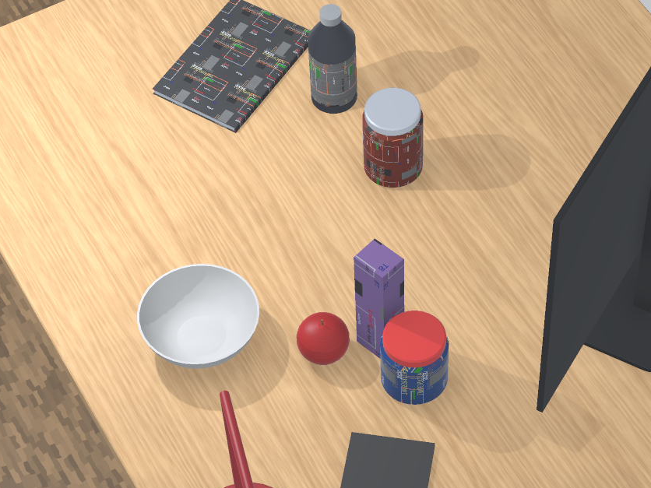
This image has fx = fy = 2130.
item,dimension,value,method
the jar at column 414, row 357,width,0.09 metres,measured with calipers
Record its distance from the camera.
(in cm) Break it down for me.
True span = 9.0 cm (as stated)
Opposite edges: (380, 357), (448, 357)
Apparent span = 448 - 380 = 68 px
Depth = focal length × true span / apparent span = 2130 × 9.0 / 68 = 281.9 cm
